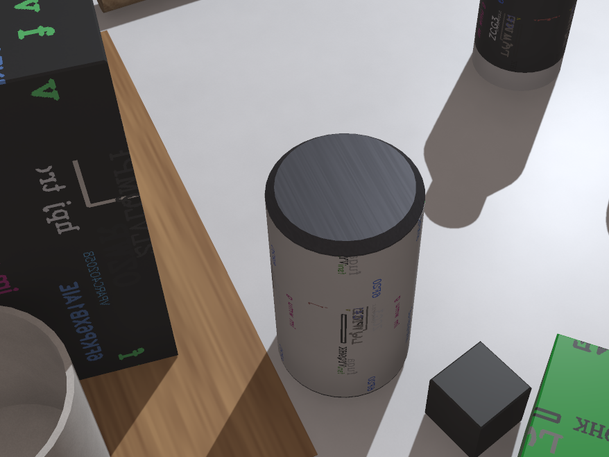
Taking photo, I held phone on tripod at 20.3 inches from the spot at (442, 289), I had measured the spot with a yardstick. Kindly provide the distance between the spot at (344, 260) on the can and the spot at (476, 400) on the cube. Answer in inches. It comes to 4 inches.
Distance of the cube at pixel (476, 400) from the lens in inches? It's 17.3 inches away.
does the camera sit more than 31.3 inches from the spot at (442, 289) No.
